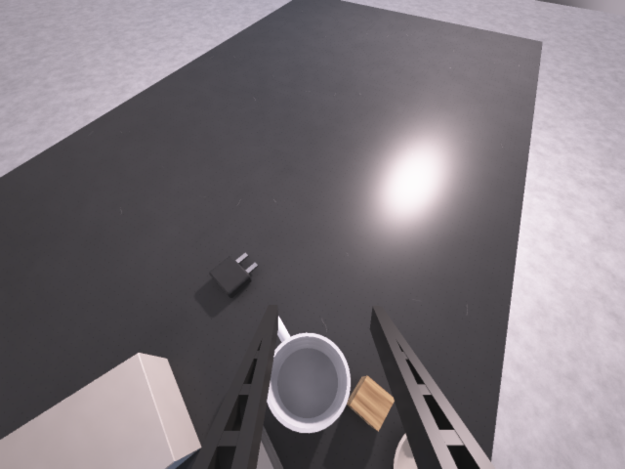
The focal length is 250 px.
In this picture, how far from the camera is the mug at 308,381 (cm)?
roughly 28.8 centimetres
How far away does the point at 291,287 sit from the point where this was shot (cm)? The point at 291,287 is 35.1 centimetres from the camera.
35.1 centimetres
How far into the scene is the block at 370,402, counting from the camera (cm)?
roughly 25.4 centimetres
